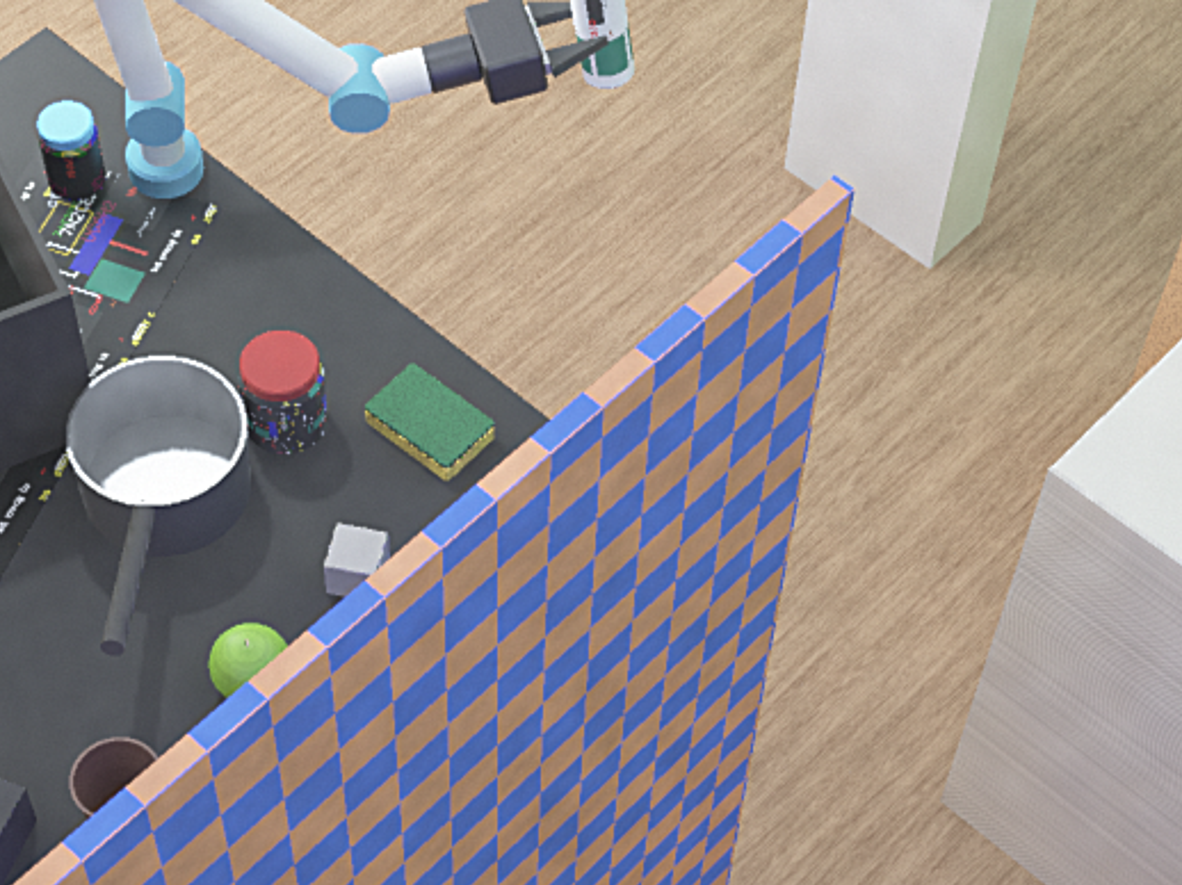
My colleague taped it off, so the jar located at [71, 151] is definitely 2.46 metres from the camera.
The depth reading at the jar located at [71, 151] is 2.46 metres.
